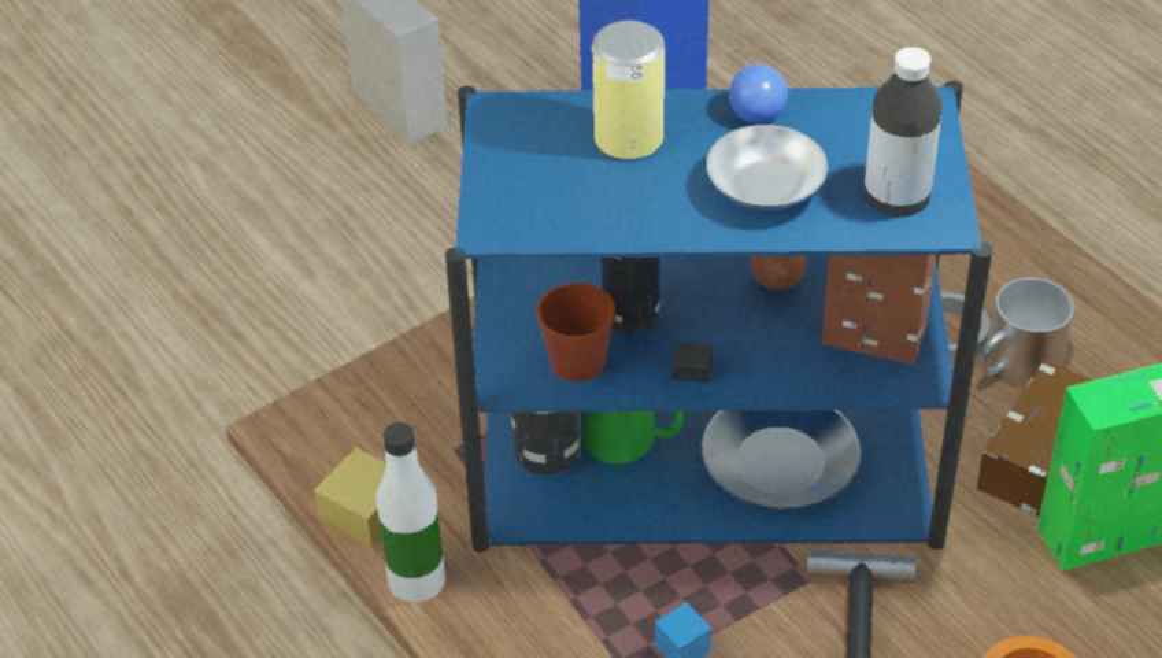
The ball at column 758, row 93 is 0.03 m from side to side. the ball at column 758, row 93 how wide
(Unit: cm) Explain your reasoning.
Real size = 3.0 cm (from the question)
Answer: 3.0 cm
